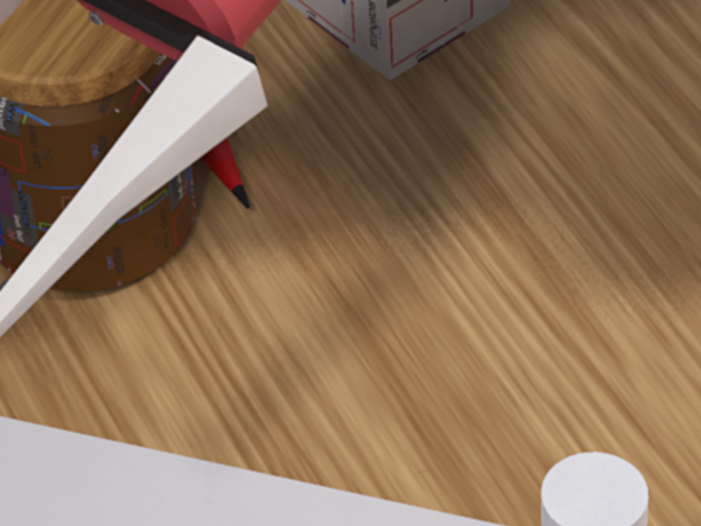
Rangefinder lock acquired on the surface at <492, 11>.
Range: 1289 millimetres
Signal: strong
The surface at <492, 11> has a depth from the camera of 1289 millimetres.
